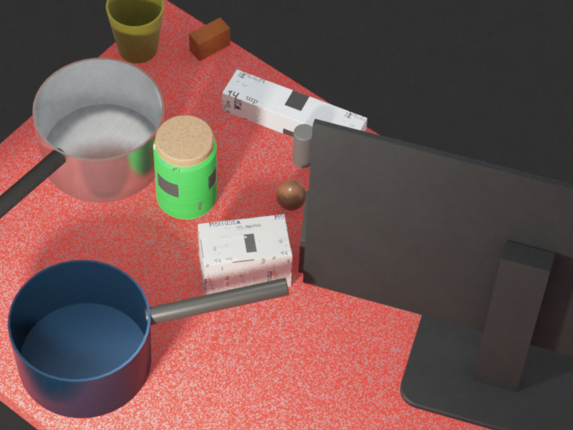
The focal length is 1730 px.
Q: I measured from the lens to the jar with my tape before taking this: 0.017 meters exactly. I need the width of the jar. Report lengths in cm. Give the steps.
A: 0.017 meters can't be right, so I'll go by the picture.
Depth: about 218.3 cm
Opposite edges: (154, 167), (216, 167)
Size in the image = 216 - 154 = 62 px
Physical size = depth * size in the image / focal length = 218.3 * 62 / 1730 = 7.8 cm
